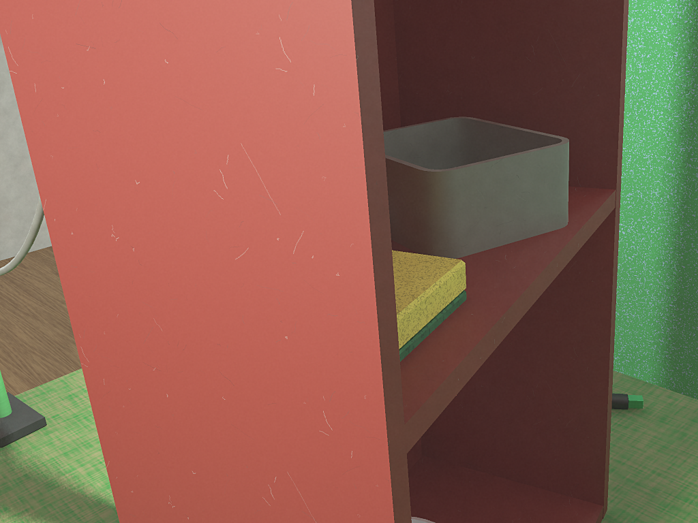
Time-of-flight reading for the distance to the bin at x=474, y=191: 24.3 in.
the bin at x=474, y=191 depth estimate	24.3 in
